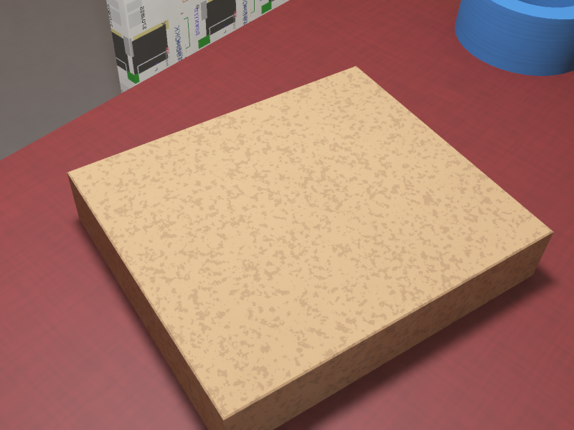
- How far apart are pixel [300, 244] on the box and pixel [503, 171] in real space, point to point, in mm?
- 171 mm
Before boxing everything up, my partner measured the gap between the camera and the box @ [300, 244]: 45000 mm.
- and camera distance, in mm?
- 45000 mm can't be right. It looks like about 347 mm.
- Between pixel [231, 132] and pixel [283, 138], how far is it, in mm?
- 30 mm
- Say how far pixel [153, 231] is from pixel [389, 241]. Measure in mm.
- 119 mm
